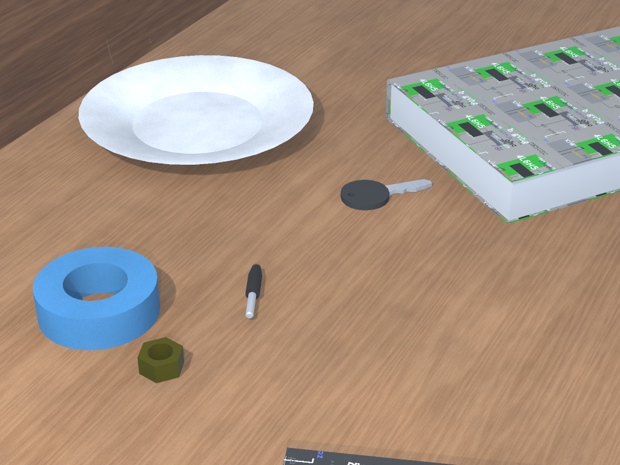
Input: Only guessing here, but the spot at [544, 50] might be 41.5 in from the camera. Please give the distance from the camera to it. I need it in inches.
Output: Approx. 31.1 in
